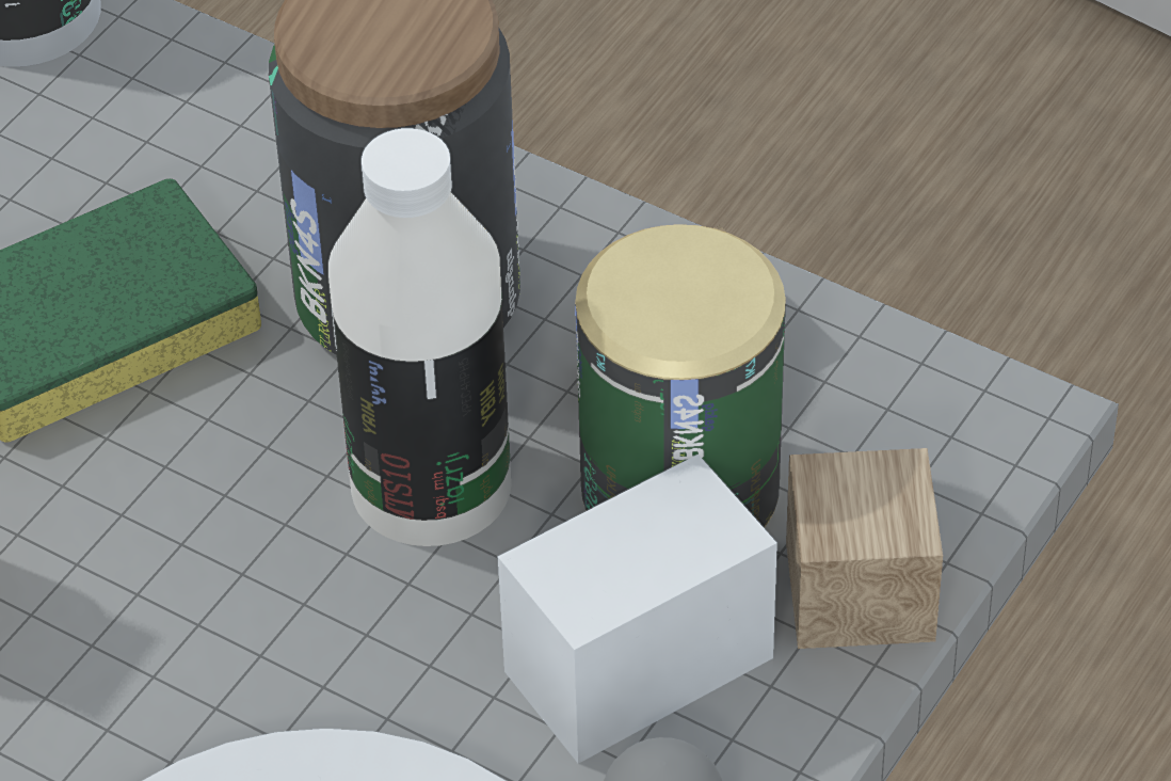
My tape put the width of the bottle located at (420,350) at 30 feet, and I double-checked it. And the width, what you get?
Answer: Roughly 0.2 feet. The 30 feet figure must have the wrong number or unit.
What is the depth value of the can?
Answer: 4.1 feet
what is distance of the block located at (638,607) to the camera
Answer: 4.1 feet
